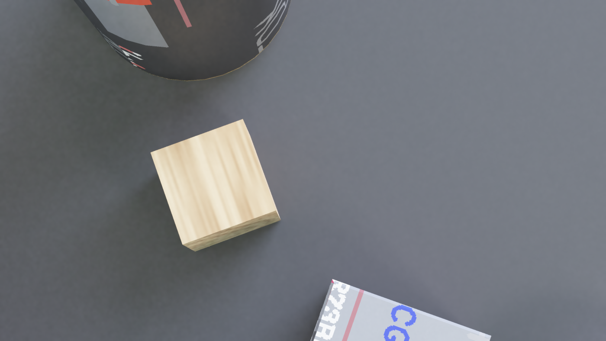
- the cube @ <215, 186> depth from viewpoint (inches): 12.4
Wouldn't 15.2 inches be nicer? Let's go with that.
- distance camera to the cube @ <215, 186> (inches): 12.4
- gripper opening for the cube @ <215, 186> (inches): 1.1
